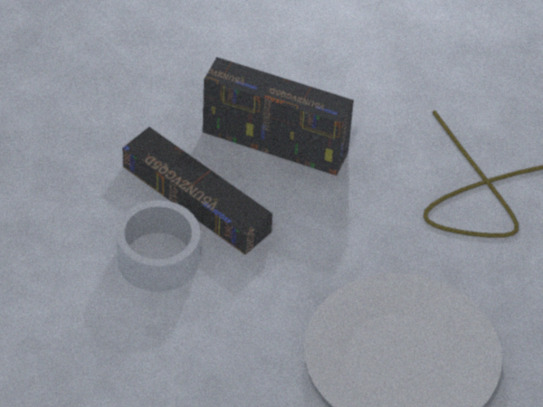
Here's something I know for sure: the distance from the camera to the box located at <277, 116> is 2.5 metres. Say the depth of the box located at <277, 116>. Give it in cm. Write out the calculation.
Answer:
Depth = 250.0 cm (given)
There's nothing to calculate: the depth is 250.0 cm.
